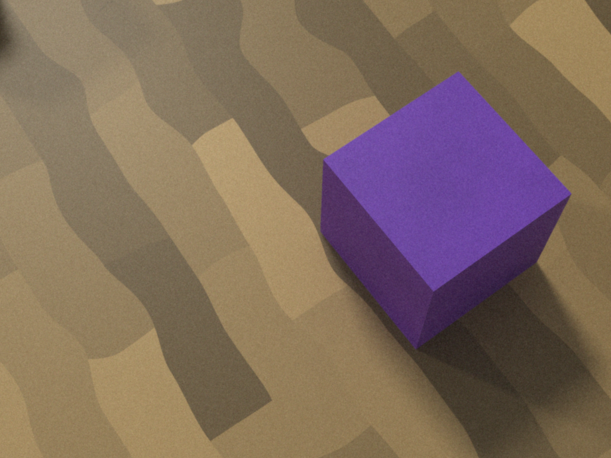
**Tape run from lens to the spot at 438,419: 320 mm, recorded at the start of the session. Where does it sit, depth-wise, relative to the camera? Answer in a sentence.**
The range from the camera to the spot at 438,419 is 320 mm.

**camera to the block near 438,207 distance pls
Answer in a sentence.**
The camera depth at the block near 438,207 is 295 mm.

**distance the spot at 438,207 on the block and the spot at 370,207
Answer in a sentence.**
The direct distance between the spot at 438,207 on the block and the spot at 370,207 works out to 18 mm.

